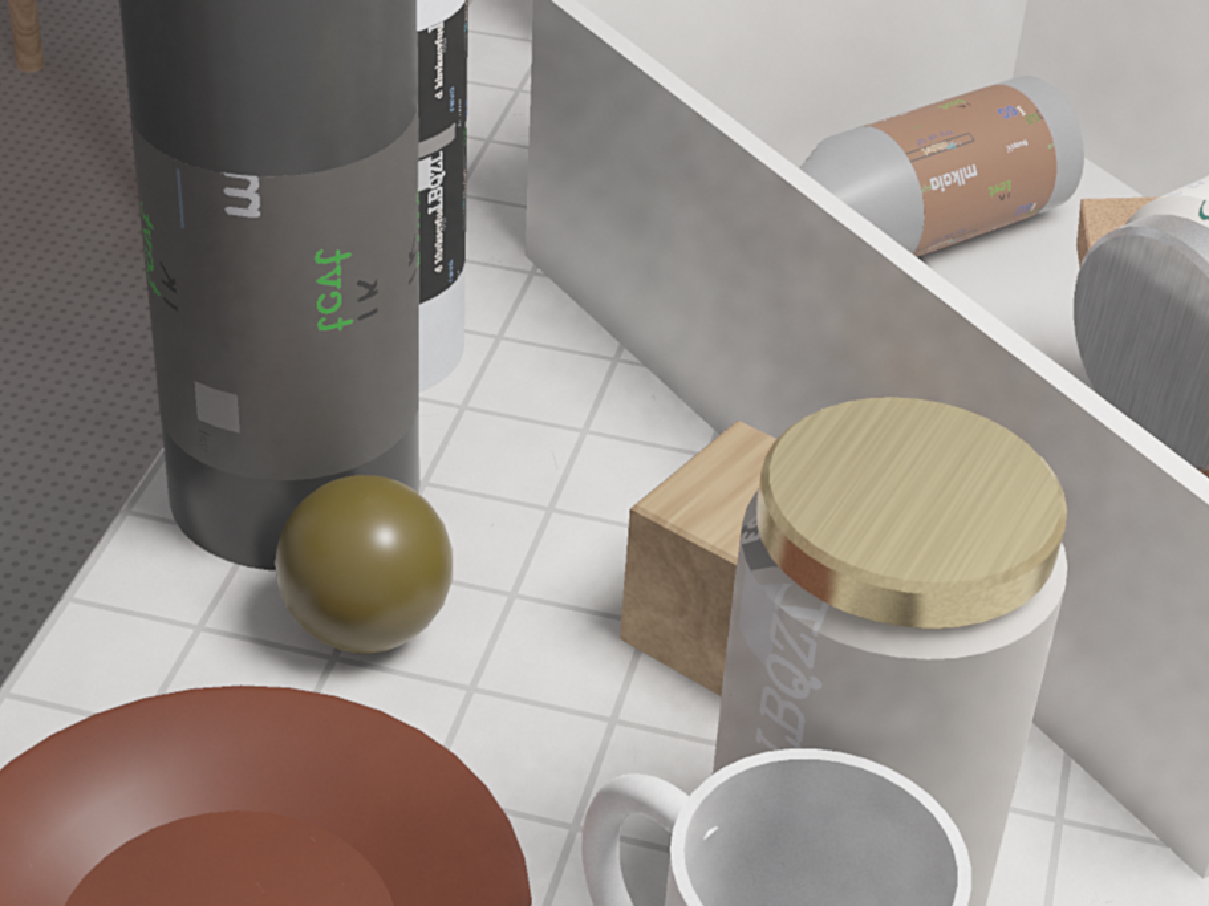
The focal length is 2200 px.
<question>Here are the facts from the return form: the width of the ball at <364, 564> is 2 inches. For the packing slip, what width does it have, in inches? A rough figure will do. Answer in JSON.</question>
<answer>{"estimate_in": 2}</answer>
